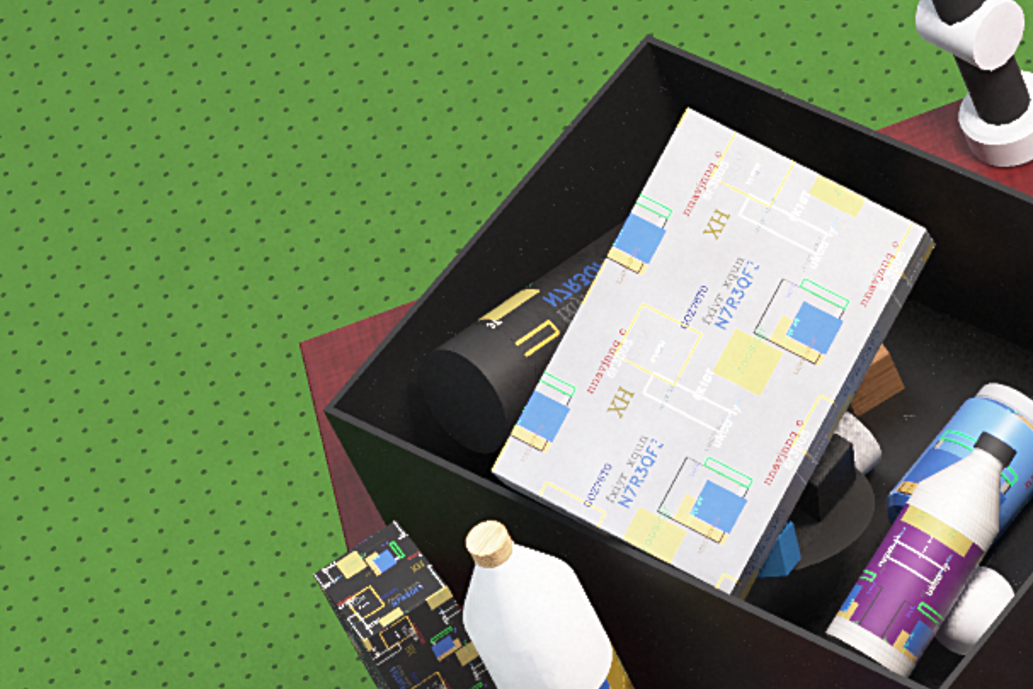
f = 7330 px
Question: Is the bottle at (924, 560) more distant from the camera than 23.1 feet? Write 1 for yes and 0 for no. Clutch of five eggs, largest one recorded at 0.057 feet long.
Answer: 0.

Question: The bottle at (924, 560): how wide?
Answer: 0.2 feet.

